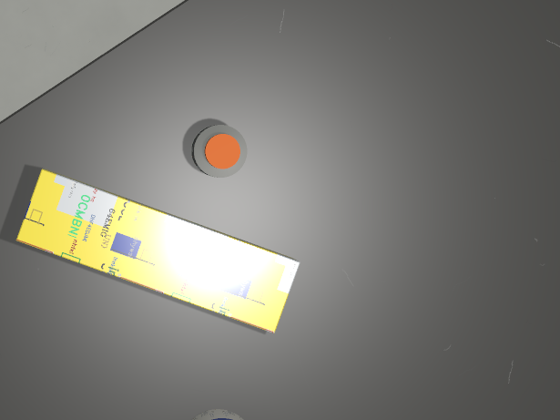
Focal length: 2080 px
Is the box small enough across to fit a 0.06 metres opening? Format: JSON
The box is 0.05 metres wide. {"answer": true}
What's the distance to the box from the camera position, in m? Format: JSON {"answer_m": 1.36}
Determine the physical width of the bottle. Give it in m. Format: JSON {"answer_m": 0.04}
